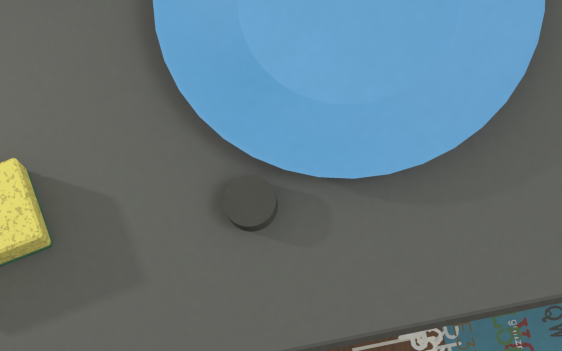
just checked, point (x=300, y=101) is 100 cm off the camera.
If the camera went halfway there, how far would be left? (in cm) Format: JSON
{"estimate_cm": 50}
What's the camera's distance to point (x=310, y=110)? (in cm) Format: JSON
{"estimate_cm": 99.6}
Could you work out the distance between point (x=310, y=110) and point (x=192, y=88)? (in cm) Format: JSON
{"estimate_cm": 7.8}
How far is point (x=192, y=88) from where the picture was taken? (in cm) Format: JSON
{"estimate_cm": 99.3}
